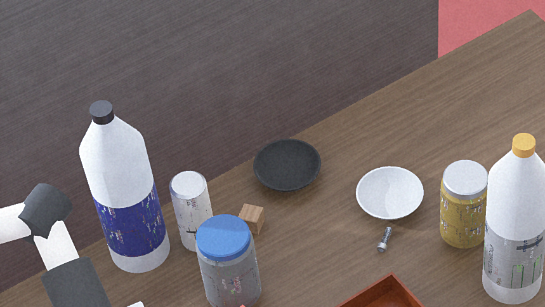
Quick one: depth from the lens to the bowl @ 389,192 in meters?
2.1
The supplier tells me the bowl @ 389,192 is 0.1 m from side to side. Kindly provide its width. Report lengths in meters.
0.1
